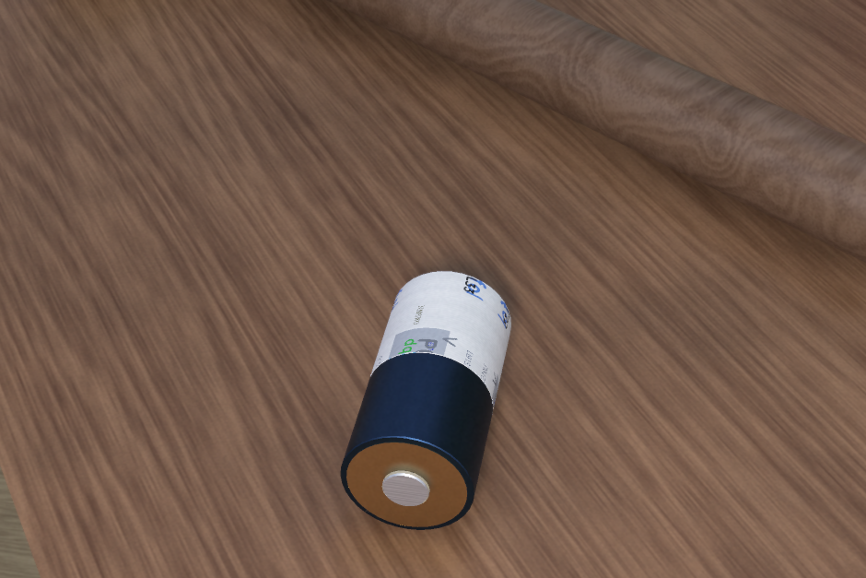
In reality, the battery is 2.5 cm wide.
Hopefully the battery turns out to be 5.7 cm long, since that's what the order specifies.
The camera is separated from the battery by 24.6 cm.
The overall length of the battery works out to 5.5 cm.
